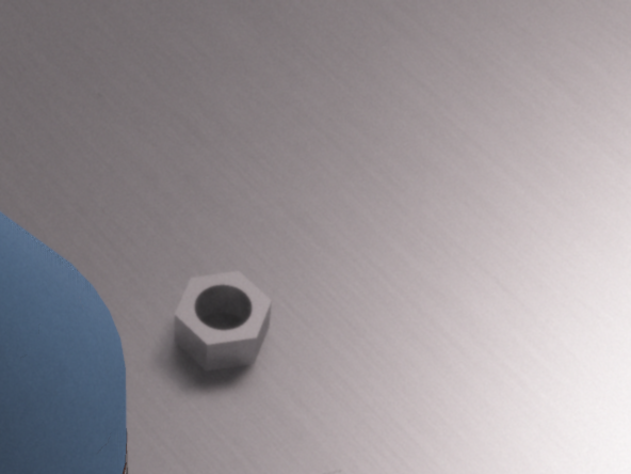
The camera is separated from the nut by 415 millimetres.
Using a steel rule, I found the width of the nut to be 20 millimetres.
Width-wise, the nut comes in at 20 millimetres.
